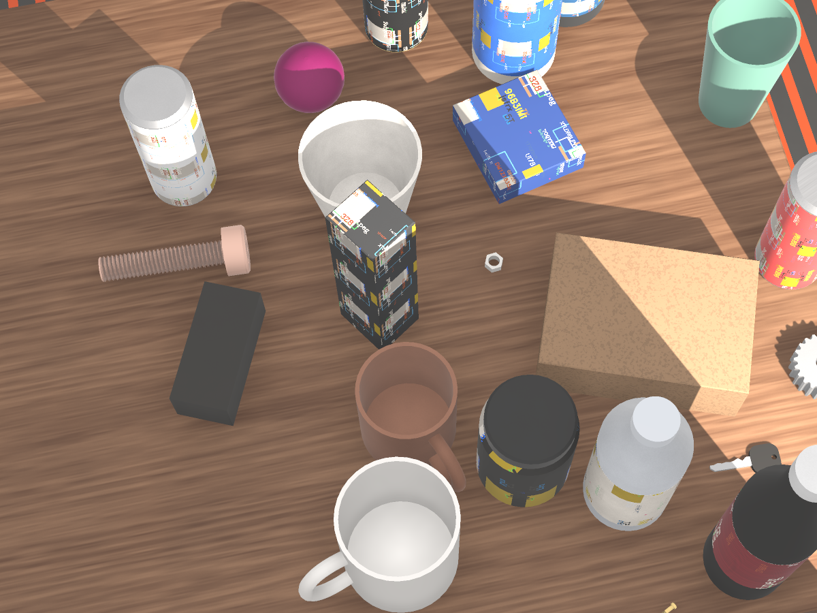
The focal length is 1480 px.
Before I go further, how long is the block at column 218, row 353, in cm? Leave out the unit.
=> 10.1
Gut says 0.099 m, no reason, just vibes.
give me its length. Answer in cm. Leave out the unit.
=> 10.1
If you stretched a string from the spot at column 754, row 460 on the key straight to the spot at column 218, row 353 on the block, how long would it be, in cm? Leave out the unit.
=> 40.2
